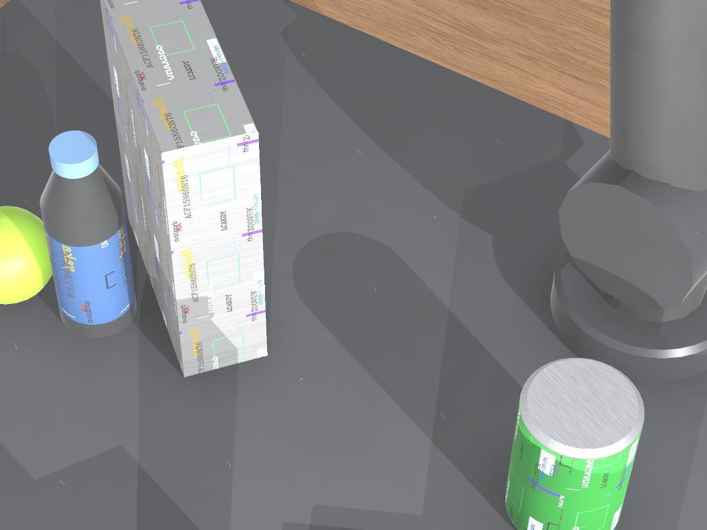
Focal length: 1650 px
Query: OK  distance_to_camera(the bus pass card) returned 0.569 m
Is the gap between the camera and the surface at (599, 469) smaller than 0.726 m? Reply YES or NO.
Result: NO.
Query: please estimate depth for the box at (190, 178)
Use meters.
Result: 0.98
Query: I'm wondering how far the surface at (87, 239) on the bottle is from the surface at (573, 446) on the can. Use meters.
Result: 0.341
